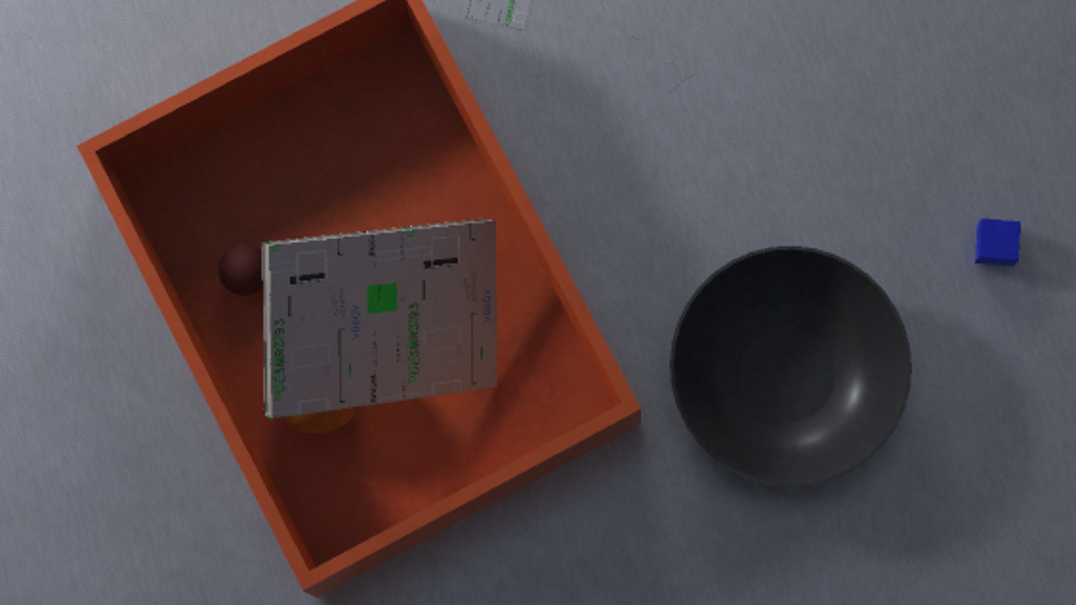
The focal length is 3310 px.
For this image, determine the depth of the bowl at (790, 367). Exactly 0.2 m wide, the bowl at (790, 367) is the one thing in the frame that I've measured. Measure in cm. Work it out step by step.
True size = 20.0 cm (given)
Edge pixels: (670, 366), (910, 366)
Apparent size = 910 − 670 = 240 px
Depth = focal length × true size / apparent size = 3310 × 20.0 / 240 = 275.8 cm
